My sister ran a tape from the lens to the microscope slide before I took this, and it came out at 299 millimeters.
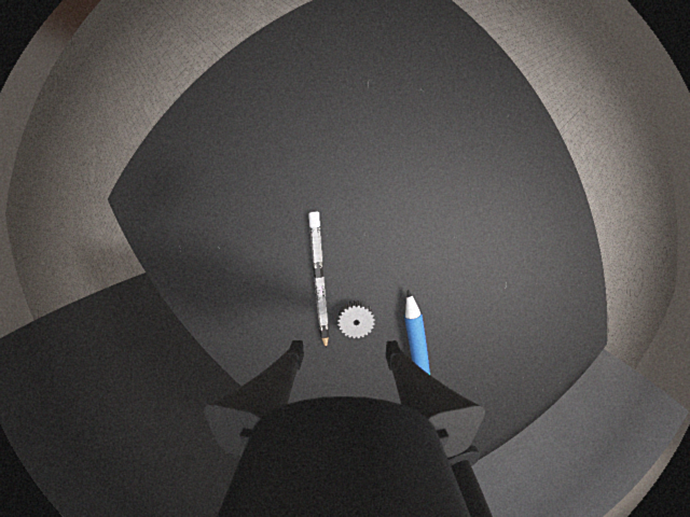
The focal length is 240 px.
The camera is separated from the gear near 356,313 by 227 millimeters.
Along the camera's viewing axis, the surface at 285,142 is 209 millimeters out.
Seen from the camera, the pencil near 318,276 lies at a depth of 226 millimeters.
